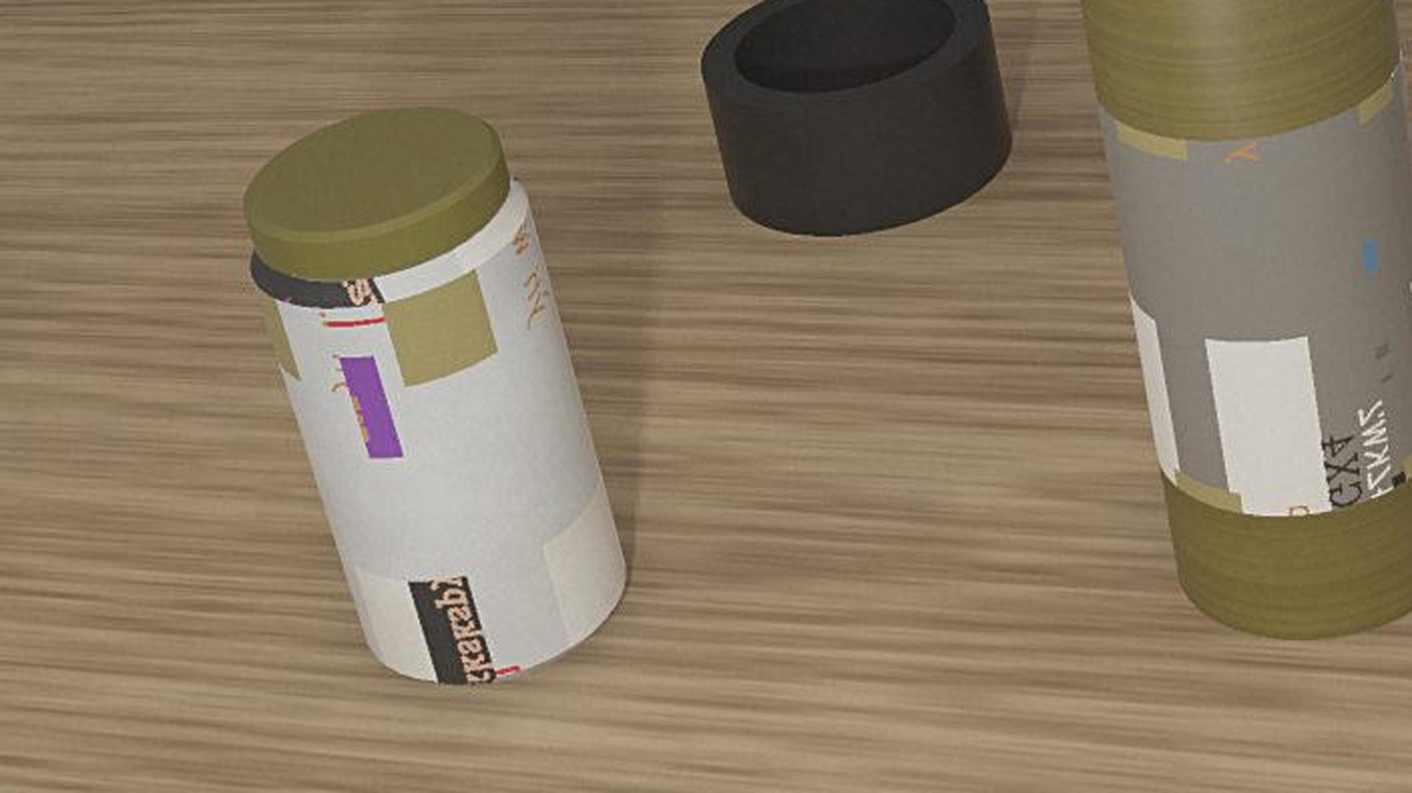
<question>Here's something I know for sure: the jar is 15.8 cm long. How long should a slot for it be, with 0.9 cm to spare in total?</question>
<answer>16.7 cm.</answer>
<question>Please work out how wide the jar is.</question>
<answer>7.4 cm.</answer>
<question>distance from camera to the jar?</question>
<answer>86.5 cm.</answer>
